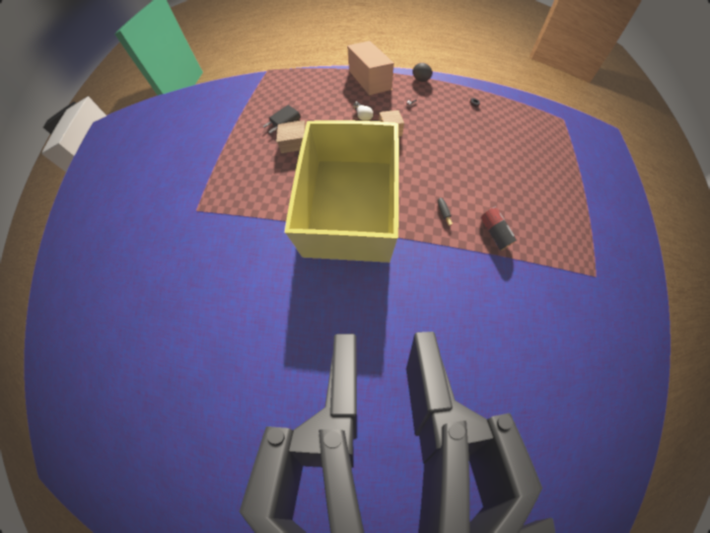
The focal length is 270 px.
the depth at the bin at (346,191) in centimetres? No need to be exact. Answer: Estimated at 34 cm.
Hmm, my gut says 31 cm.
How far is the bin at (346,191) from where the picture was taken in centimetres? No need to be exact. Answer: I'd say 34 cm.
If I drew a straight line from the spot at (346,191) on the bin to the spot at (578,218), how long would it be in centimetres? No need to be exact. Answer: About 36 cm apart.
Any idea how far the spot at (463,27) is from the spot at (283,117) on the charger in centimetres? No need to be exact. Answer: Around 253 cm.
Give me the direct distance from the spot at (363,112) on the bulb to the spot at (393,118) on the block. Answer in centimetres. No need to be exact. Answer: 5 cm or so.
